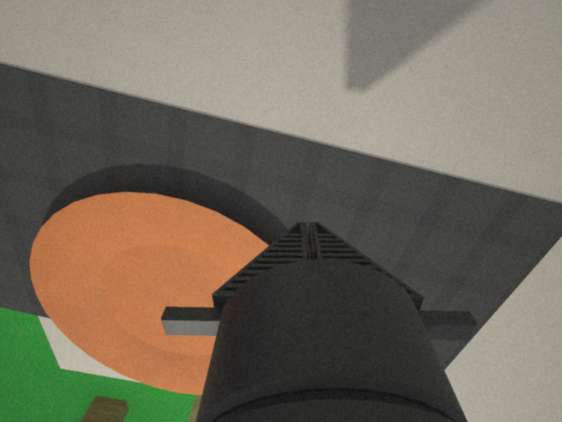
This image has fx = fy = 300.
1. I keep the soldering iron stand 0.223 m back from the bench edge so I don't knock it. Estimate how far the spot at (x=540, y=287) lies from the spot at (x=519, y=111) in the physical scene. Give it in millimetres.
150 mm.
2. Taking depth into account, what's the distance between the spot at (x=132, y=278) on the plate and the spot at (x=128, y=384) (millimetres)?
2464 mm.
